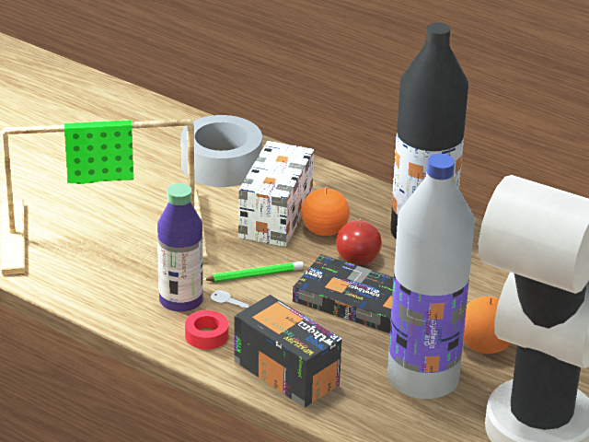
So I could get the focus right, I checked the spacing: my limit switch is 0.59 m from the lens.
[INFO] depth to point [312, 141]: 3.97 m
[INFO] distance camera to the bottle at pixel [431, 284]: 2.04 m
